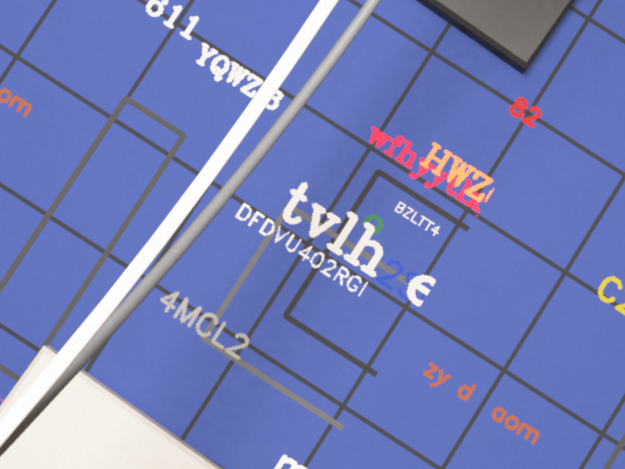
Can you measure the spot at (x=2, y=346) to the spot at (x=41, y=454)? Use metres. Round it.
0.05 m
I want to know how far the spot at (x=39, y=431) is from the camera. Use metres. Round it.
0.56 m
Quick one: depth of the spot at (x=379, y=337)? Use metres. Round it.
0.58 m
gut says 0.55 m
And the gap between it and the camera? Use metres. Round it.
0.58 m
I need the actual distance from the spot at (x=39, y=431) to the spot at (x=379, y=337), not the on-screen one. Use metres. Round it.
0.15 m
